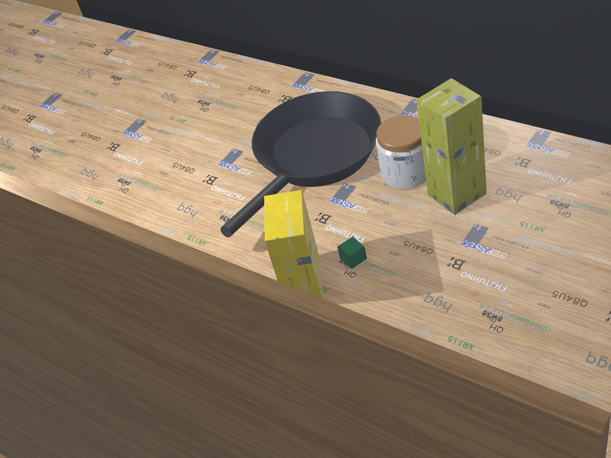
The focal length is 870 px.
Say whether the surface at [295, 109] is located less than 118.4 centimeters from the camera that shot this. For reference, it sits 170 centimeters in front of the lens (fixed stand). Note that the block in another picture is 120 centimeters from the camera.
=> no
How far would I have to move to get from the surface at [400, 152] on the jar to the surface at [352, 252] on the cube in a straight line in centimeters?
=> 19.8 centimeters
